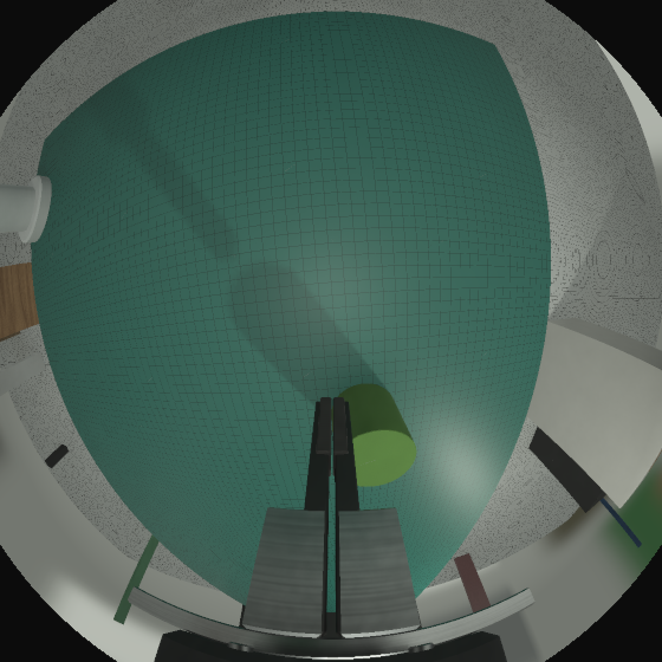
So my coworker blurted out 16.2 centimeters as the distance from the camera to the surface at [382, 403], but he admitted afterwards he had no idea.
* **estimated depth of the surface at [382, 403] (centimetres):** 15.8
